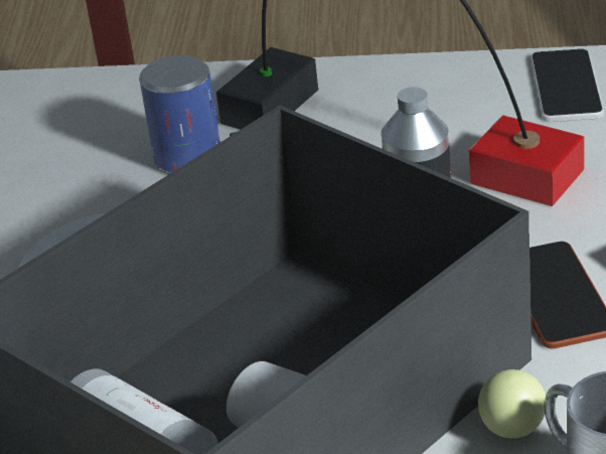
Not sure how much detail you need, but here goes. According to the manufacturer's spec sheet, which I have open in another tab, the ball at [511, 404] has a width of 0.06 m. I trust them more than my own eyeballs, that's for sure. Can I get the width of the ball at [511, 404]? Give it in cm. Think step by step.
True span ≈ 6.0 cm (given)
No estimate is needed, so the answer is 6.0 cm.
